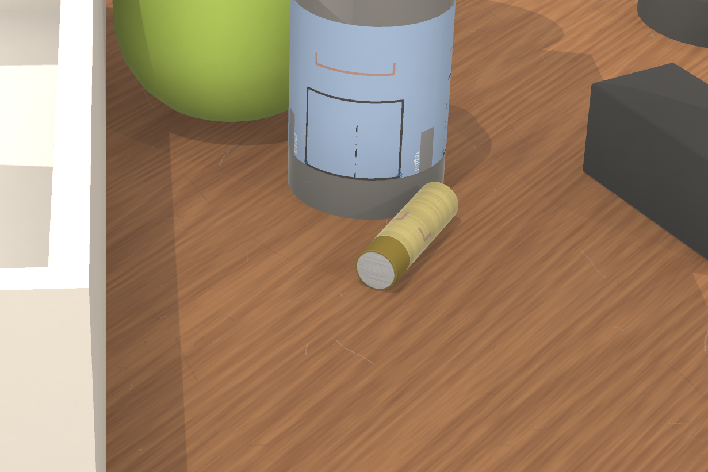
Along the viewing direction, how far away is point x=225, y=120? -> about 28.3 inches
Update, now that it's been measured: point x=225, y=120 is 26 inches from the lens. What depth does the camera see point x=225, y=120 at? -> 26 inches
